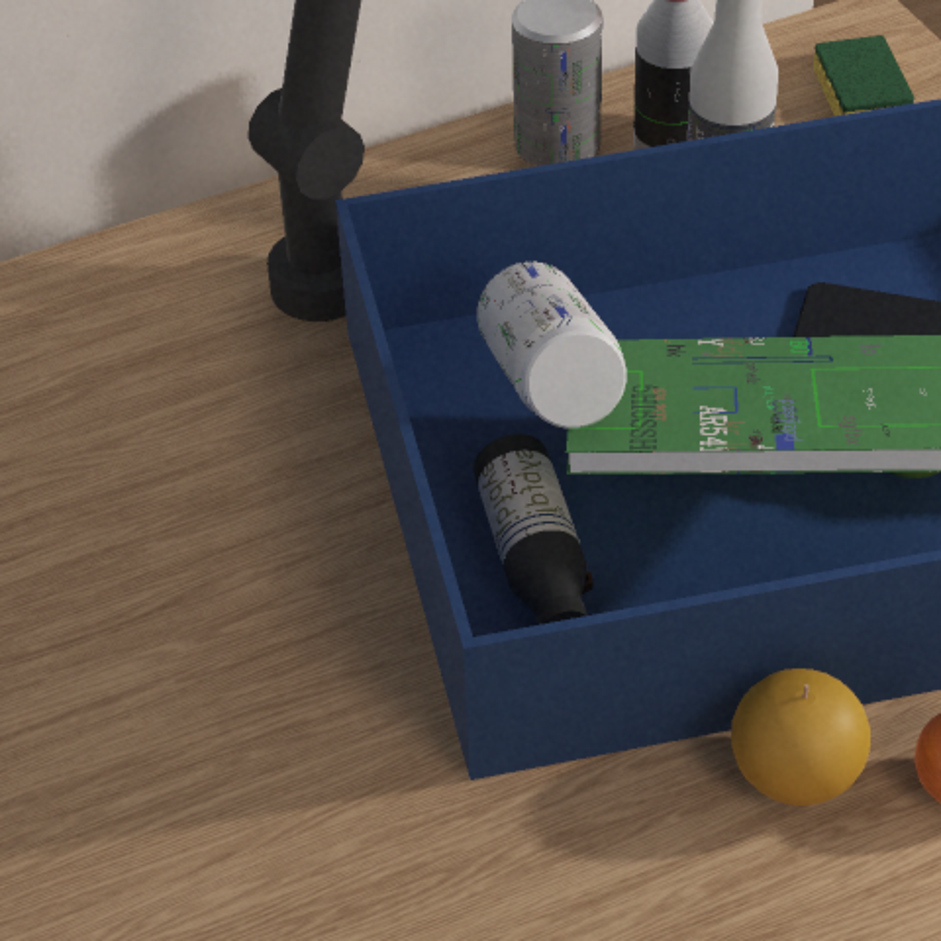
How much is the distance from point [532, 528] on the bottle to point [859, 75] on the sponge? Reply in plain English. The Euclidean distance from point [532, 528] on the bottle to point [859, 75] on the sponge measures 0.56 meters.
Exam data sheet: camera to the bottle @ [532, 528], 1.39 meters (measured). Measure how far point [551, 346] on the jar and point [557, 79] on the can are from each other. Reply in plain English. Measured in 3D, the distance from point [551, 346] on the jar to point [557, 79] on the can is 0.38 meters.
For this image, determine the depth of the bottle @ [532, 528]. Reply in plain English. The camera is separated from the bottle @ [532, 528] by 1.39 meters.
